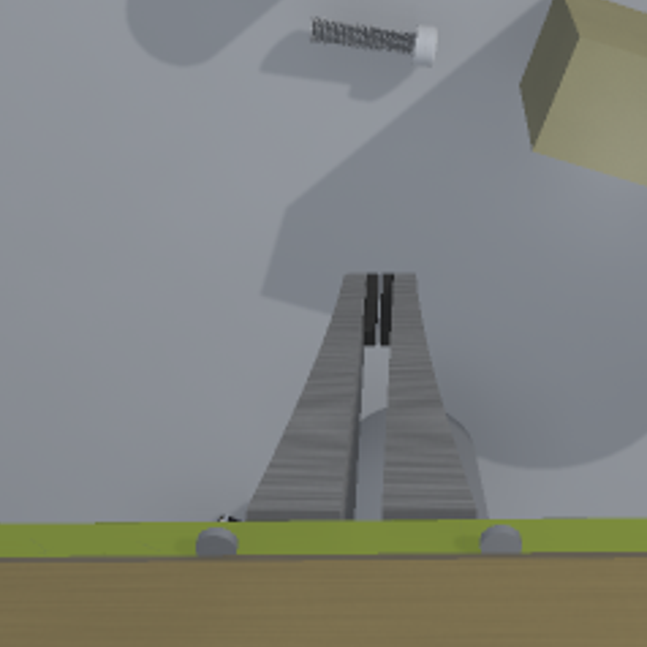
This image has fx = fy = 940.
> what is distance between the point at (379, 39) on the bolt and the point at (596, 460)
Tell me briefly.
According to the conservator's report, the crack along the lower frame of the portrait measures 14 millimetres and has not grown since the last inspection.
roughly 189 millimetres
